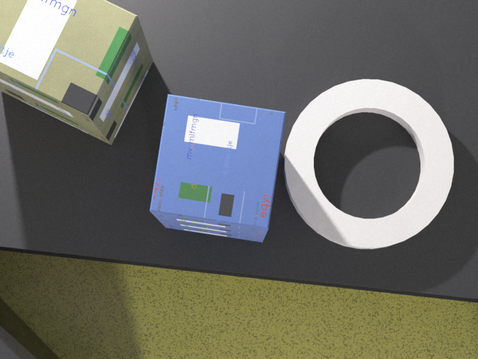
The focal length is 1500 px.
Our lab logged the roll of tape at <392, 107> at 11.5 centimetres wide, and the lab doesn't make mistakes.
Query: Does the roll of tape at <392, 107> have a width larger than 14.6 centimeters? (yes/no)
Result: No
